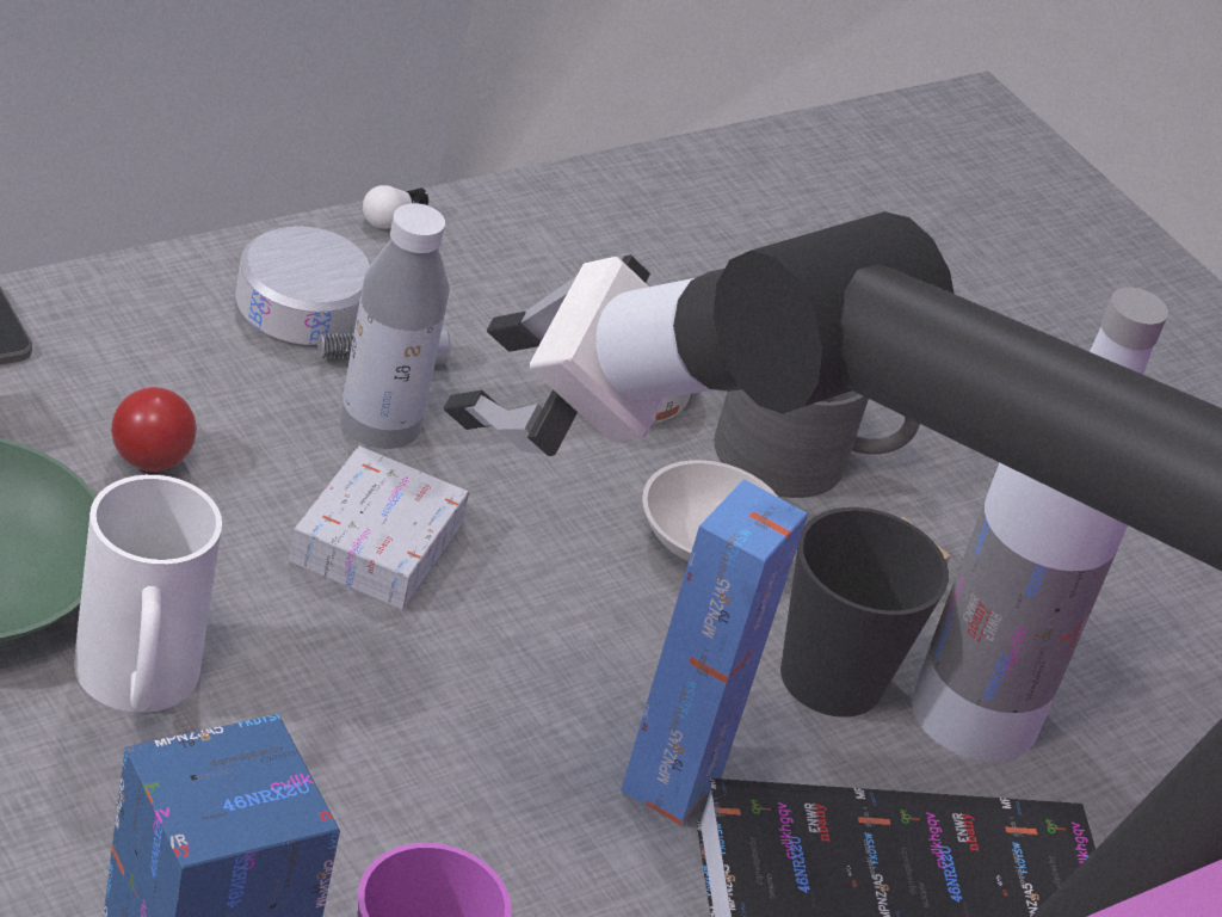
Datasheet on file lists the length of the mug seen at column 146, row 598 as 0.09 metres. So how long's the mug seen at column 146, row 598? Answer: 0.09 metres.
